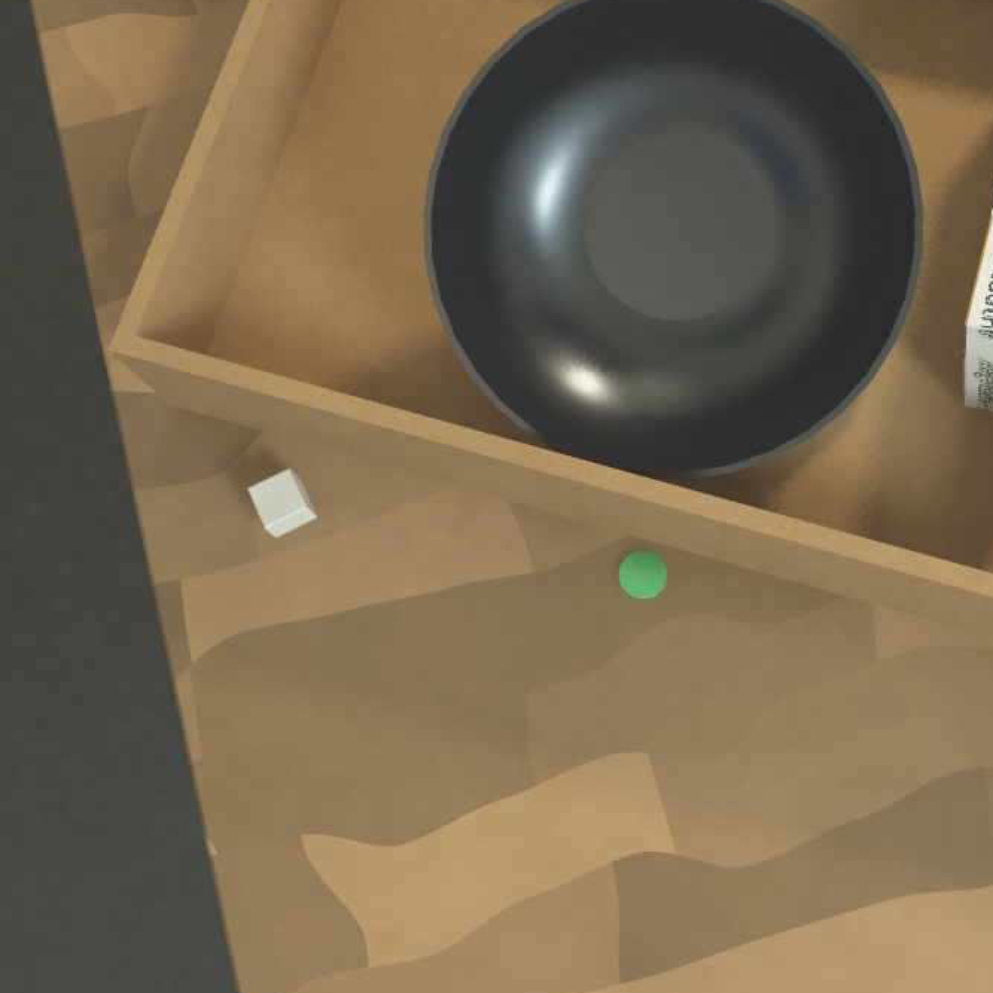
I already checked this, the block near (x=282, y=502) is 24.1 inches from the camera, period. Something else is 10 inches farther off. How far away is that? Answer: It works out to 34.1 inches.
